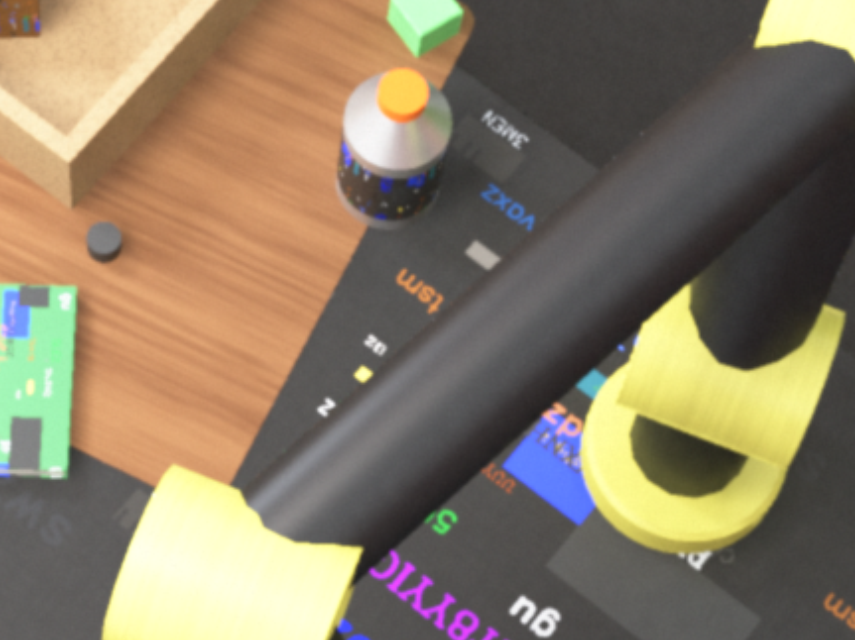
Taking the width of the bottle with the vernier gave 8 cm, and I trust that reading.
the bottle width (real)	8 cm
